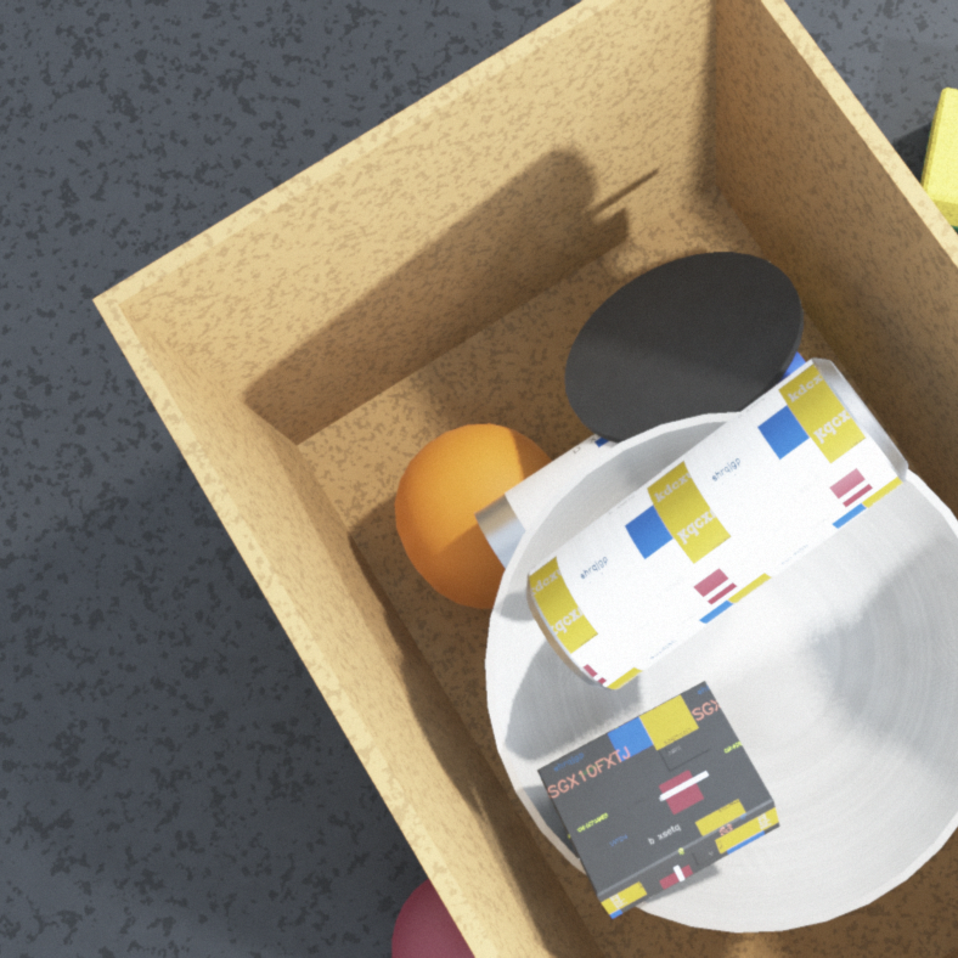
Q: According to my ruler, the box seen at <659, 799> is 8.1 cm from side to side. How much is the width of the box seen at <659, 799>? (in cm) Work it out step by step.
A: Physical size ≈ 8.1 cm (from the question)
No estimate is needed, so the answer is 8.1 cm.
